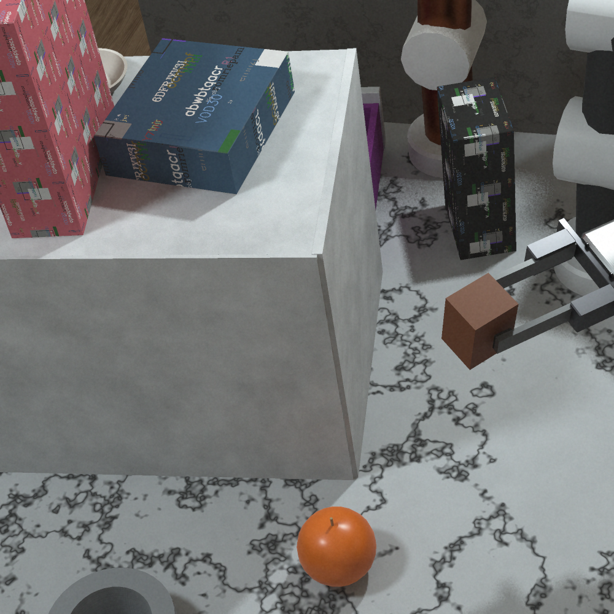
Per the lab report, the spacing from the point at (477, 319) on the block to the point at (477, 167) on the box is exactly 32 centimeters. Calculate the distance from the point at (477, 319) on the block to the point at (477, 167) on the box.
32 centimeters
